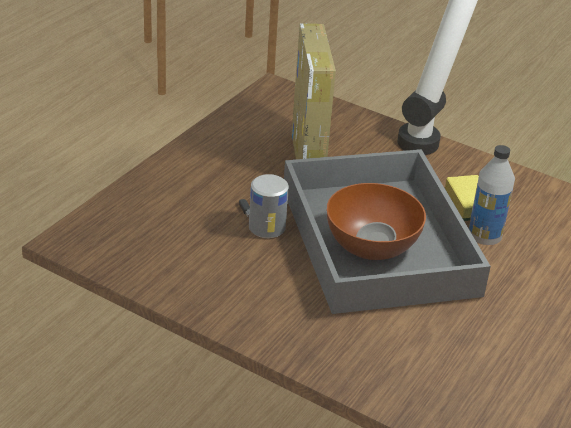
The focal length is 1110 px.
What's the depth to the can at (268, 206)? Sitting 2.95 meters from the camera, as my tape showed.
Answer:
2.95 meters
